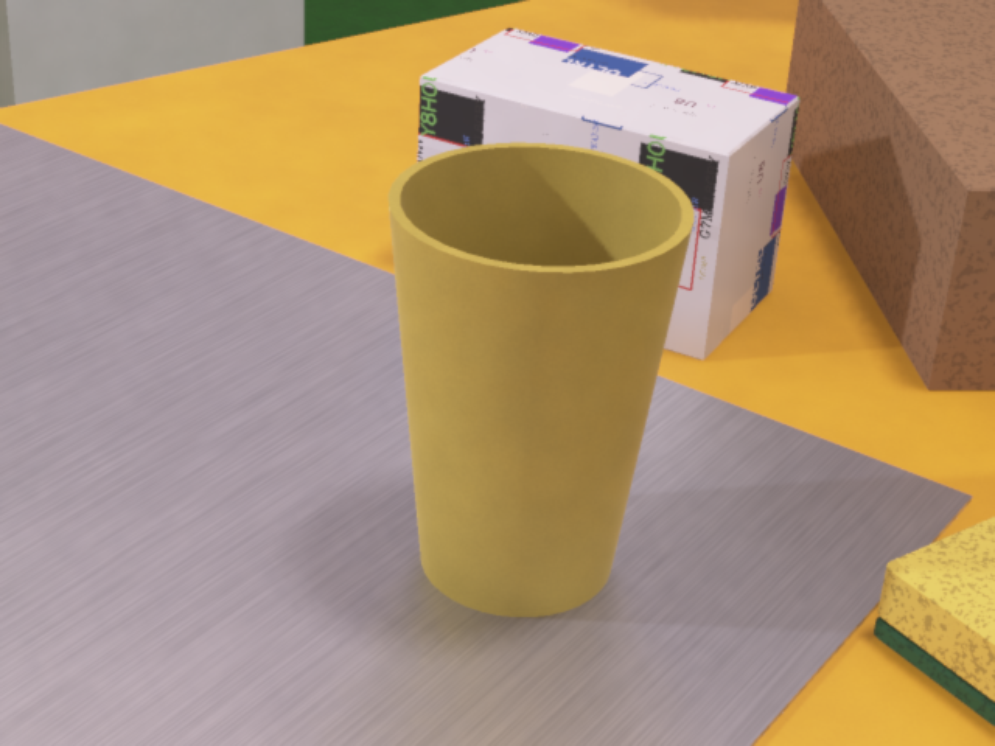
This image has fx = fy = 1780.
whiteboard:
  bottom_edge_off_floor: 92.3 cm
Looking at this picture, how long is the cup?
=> 12.6 cm
